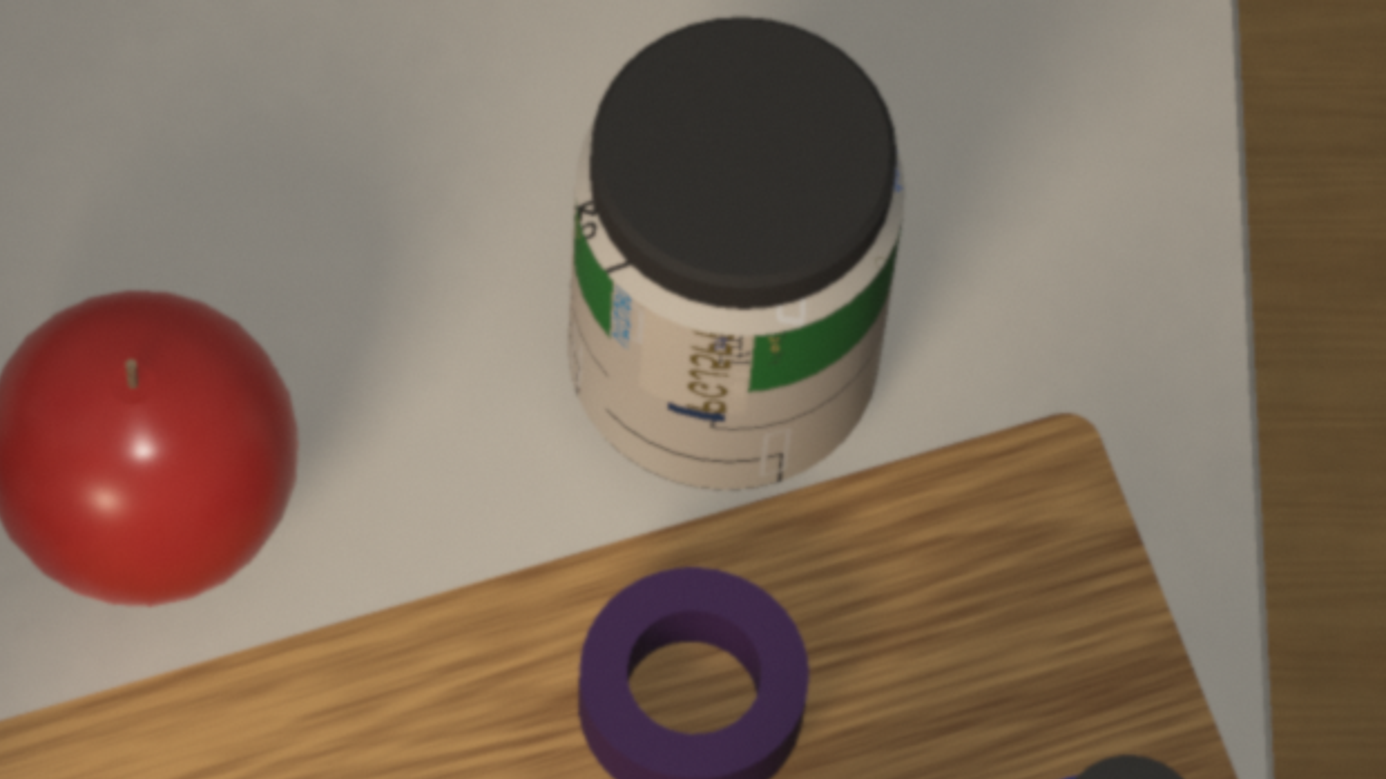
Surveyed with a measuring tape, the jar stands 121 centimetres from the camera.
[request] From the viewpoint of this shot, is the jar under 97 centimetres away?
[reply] no
